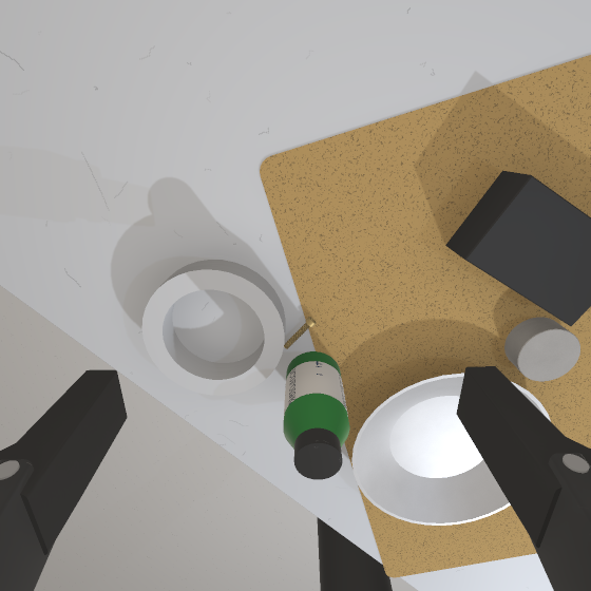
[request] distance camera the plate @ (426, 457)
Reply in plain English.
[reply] Somewhere near 35.1 centimetres.
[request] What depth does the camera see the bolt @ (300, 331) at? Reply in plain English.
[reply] Close to 30.1 centimetres.
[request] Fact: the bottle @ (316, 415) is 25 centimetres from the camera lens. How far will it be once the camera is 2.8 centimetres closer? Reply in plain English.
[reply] Going by the figure you gave, it's 22.2 centimetres.
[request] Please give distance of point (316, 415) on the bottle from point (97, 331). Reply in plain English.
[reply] I get 19.3 centimetres.
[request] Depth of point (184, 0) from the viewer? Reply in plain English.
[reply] 22.7 centimetres from the camera.
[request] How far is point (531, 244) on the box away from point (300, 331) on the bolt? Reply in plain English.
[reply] It comes to 17 centimetres.
